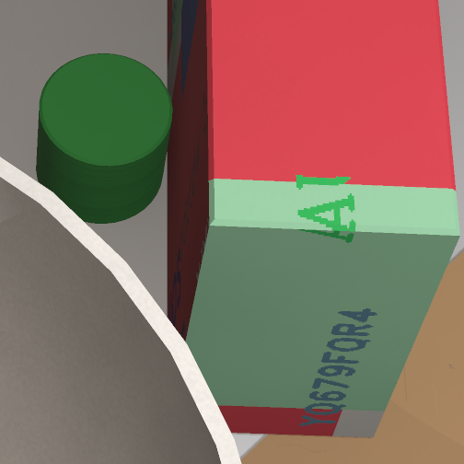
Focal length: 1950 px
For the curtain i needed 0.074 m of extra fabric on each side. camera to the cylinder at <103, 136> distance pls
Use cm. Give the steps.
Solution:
Real size: about 2.6 cm
Opposite edges: (38, 135), (168, 141)
Size in pixels = sqrt((168 - 38)^2 + (141 - 135)^2) = 130 px
Distance from the camera = focal length * real size / size in pixels = 1950 * 2.6 / 130 = 39.0 cm
